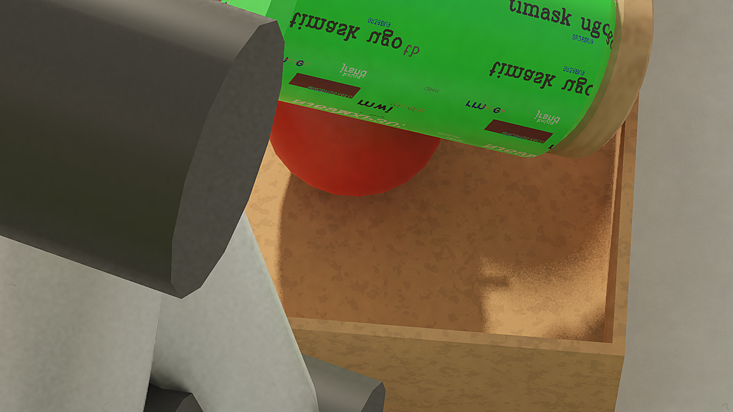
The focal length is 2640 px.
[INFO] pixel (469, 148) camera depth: 38.9 inches
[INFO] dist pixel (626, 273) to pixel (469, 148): 4.9 inches
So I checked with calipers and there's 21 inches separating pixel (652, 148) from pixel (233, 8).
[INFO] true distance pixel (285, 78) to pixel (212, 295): 12.1 inches
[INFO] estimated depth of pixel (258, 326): 23.4 inches
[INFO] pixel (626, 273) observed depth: 34.9 inches
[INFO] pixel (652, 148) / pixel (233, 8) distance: 21 inches
